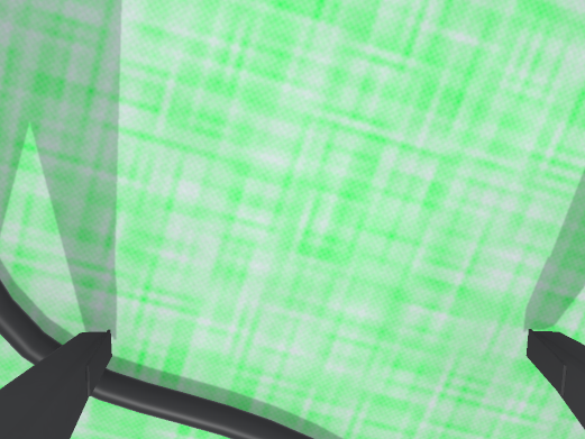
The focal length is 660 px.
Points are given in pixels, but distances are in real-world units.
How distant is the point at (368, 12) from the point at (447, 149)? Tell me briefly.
About 3.1 cm, straight-line.
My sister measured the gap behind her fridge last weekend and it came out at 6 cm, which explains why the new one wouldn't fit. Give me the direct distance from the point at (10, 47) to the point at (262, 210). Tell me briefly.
About 5.6 cm.
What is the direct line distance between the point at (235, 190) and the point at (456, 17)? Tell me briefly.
roughly 5.3 cm
